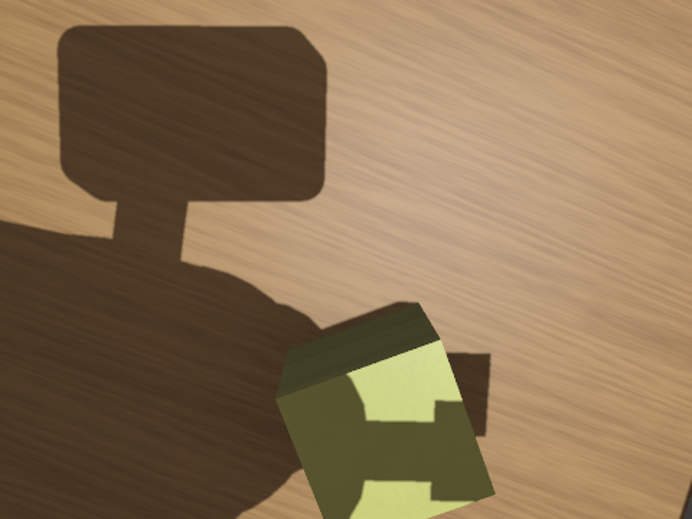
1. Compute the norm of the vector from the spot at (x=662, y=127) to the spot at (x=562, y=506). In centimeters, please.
10.9 centimetres
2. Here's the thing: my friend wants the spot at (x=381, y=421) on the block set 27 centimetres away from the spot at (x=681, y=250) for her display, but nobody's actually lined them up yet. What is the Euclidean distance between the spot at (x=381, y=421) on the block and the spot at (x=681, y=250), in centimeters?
9.7 centimetres
